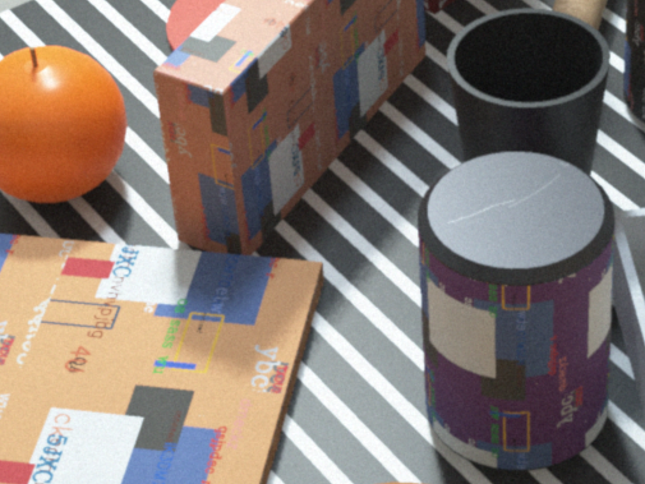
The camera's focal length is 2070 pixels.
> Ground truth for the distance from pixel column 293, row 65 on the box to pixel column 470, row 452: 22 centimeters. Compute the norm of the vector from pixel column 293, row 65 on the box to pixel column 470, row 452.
22 centimeters, as you mentioned.
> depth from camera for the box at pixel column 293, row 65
The camera is 102.5 centimeters from the box at pixel column 293, row 65.
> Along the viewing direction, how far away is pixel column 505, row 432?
That's 91.2 centimeters.
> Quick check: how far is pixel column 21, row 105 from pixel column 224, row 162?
11.4 centimeters
